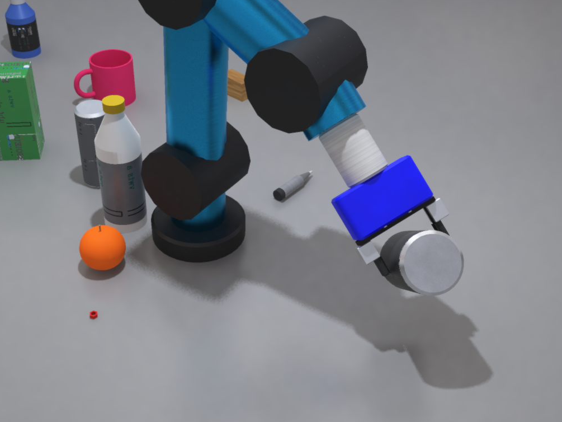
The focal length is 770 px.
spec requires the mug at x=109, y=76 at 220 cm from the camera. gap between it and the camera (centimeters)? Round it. It's 139 cm away.
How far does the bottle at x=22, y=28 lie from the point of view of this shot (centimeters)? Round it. 154 cm.
